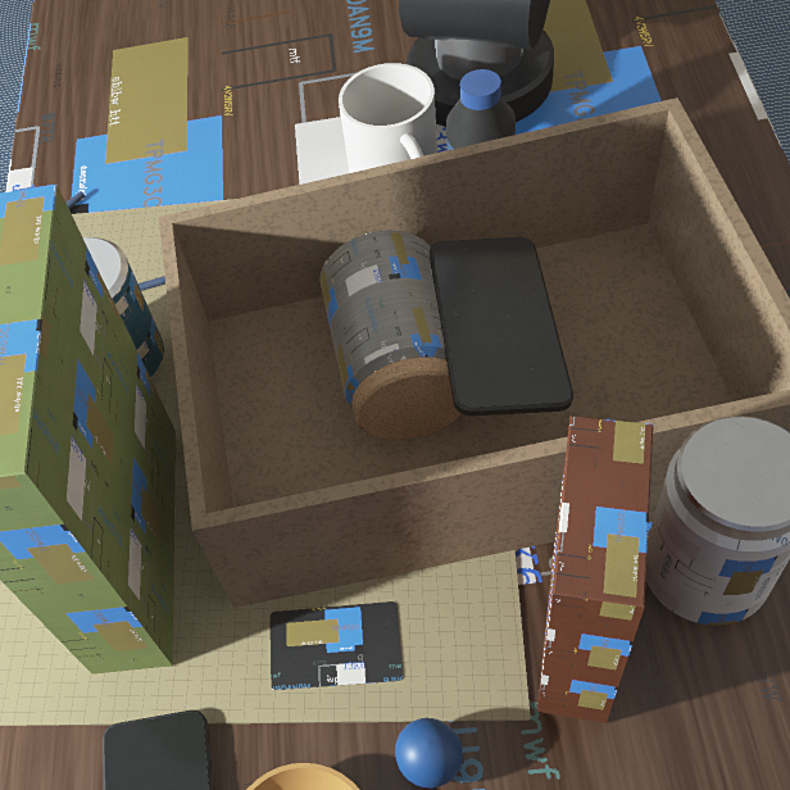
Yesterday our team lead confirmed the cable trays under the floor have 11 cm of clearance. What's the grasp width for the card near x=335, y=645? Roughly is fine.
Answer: about 5 cm
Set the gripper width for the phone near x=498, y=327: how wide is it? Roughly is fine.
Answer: about 8 cm
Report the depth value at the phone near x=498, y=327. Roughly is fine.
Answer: about 70 cm
